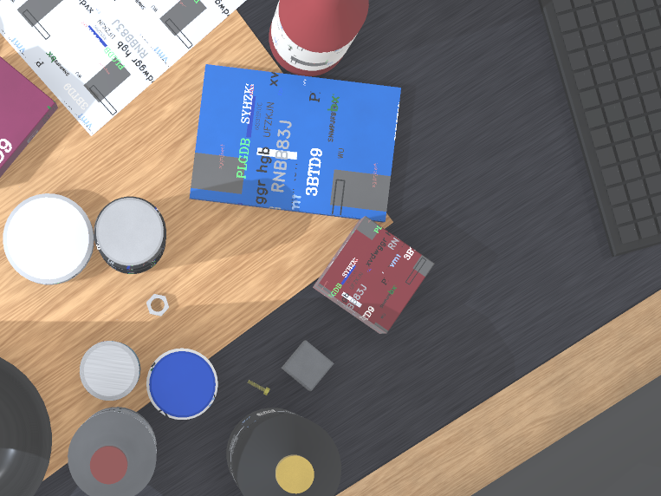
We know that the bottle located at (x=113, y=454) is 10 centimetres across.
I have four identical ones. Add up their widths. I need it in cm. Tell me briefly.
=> That would be 40 centimetres.
